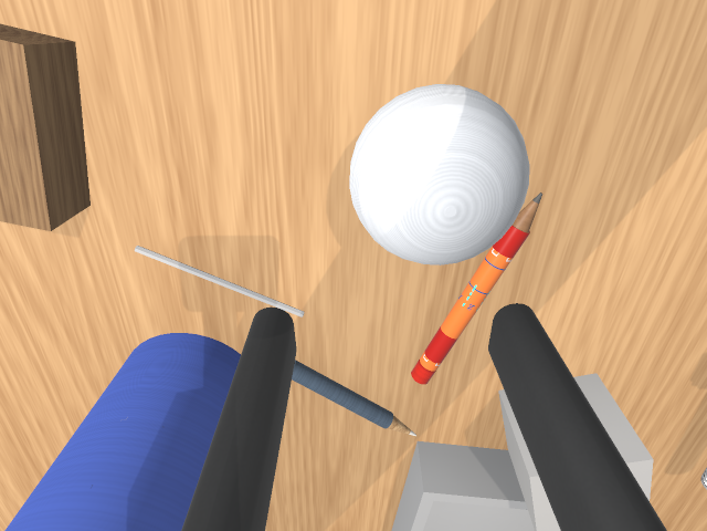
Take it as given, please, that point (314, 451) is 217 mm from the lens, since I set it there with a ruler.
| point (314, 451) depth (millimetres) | 217 |
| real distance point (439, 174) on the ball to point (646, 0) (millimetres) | 85 |
